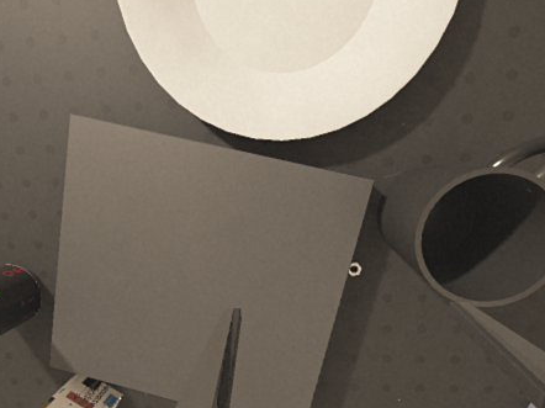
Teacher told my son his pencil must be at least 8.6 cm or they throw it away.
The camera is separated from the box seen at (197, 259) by 22.5 cm.
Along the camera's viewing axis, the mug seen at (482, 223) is 21.6 cm out.
